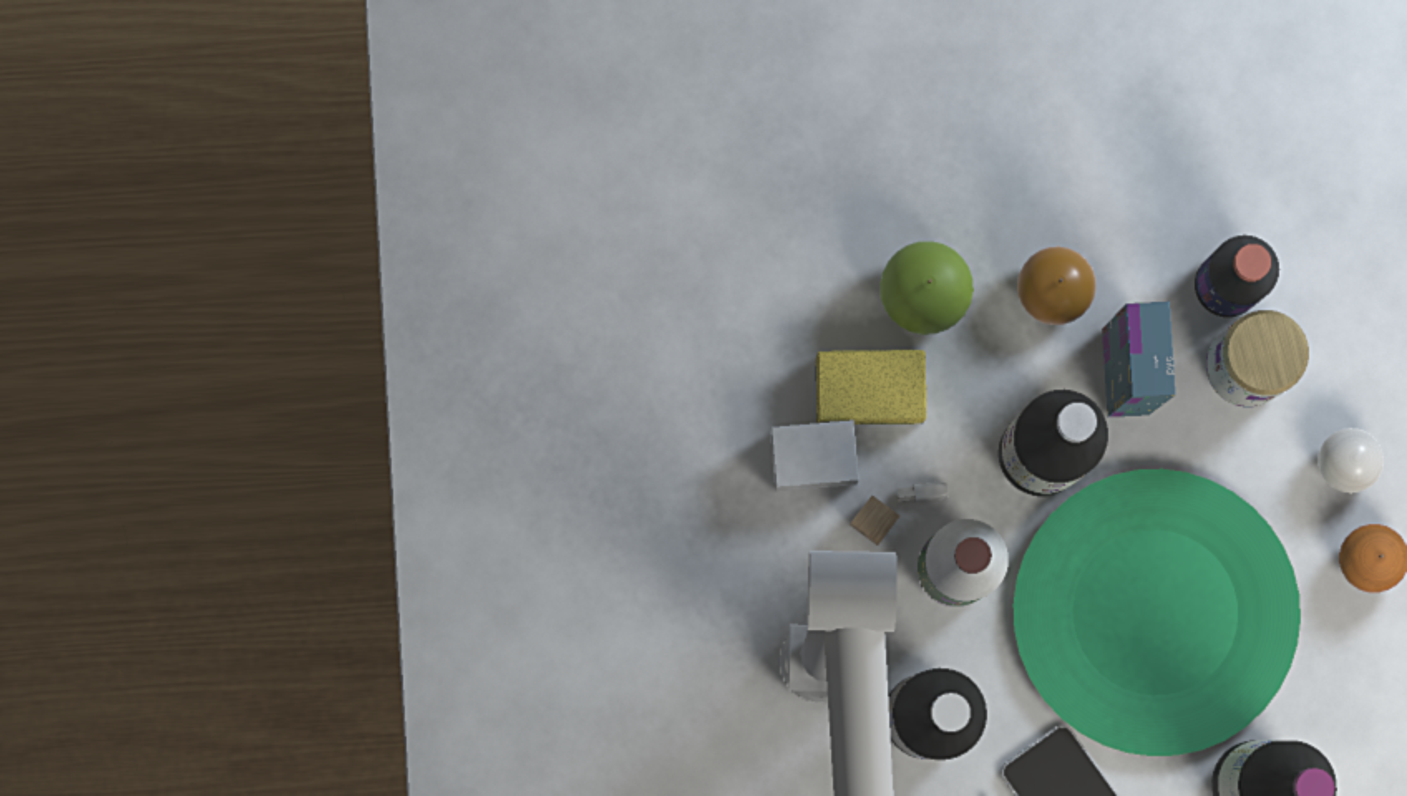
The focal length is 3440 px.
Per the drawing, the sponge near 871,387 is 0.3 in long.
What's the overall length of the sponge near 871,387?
0.3 in can't be right. It looks like about 0.3 ft.
